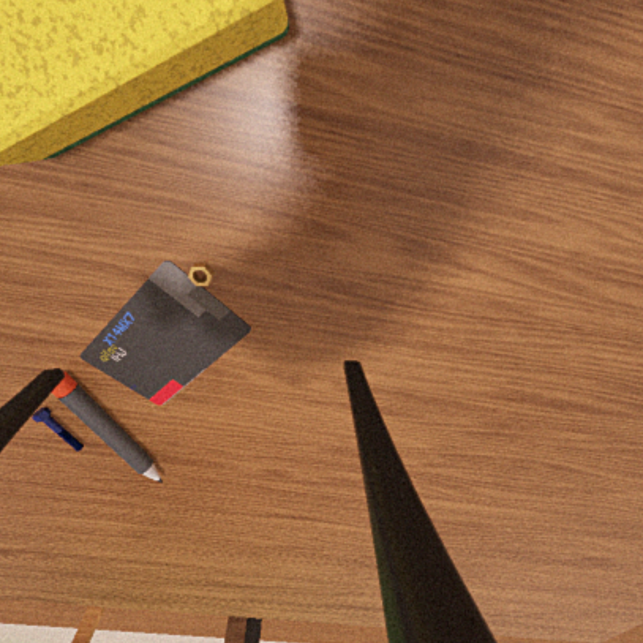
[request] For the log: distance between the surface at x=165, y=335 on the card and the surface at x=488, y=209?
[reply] 16.7 centimetres
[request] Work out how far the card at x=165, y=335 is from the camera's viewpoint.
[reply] 16.6 centimetres
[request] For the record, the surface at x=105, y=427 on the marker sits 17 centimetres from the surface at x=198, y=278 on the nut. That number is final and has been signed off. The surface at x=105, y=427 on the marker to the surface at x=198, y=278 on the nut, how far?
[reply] 17 centimetres
